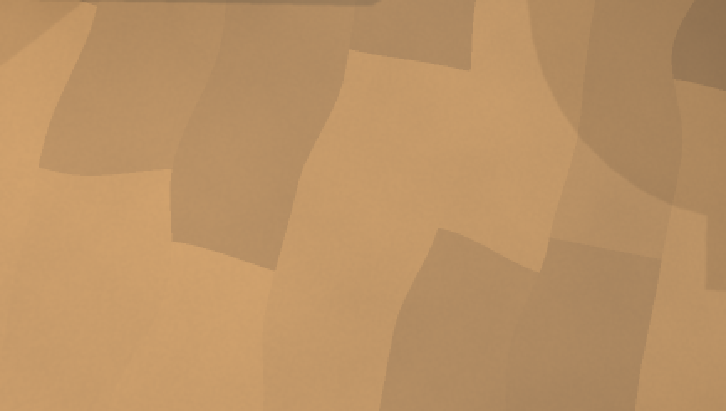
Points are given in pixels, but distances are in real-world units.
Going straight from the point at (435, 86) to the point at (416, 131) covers 10mm.
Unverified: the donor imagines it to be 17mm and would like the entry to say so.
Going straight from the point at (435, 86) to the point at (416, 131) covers 10mm.
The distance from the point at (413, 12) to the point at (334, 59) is 18mm.
